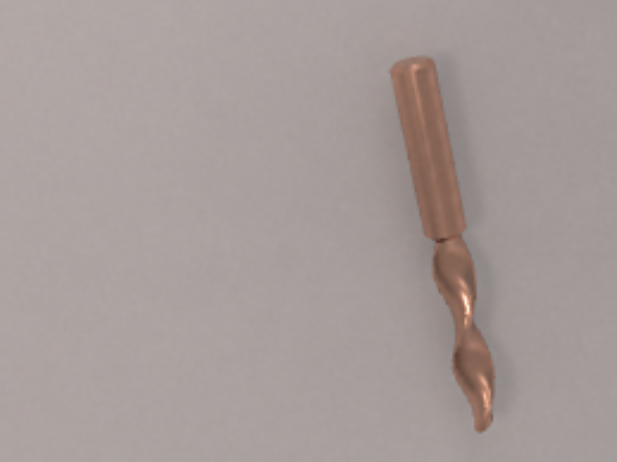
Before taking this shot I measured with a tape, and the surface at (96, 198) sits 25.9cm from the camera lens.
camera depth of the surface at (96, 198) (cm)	25.9
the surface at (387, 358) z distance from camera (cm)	27.2
